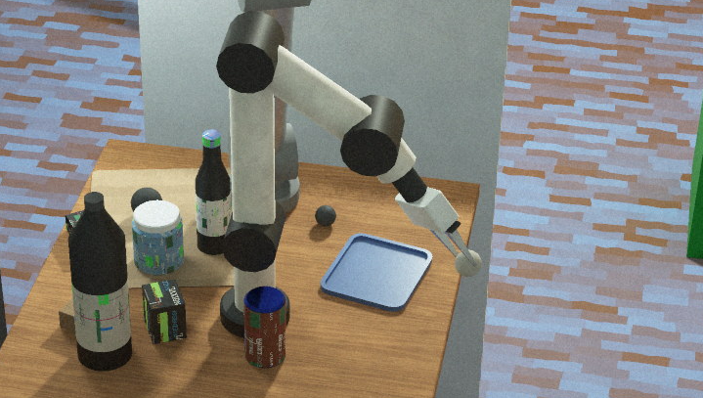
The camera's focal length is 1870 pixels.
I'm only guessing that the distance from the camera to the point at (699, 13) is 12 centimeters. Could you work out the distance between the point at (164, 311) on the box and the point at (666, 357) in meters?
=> 1.72
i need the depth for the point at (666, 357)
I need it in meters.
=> 4.38
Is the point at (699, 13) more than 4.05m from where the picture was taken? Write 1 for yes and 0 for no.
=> 1
